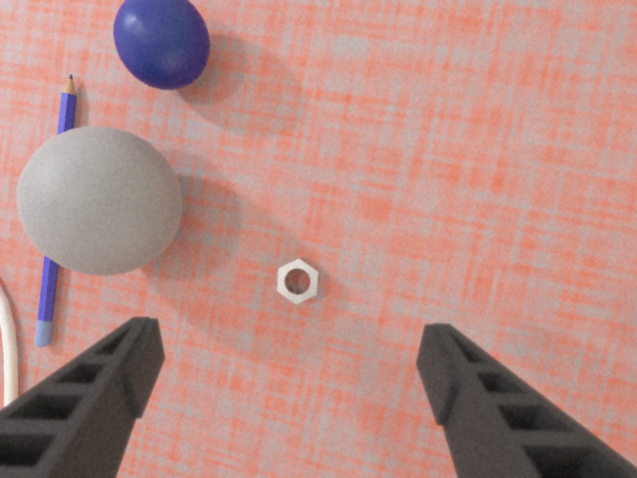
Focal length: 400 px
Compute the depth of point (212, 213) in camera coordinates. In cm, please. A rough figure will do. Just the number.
20

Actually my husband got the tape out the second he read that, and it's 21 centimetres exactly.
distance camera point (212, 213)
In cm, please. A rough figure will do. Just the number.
21

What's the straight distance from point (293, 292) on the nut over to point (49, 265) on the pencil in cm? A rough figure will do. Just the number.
14

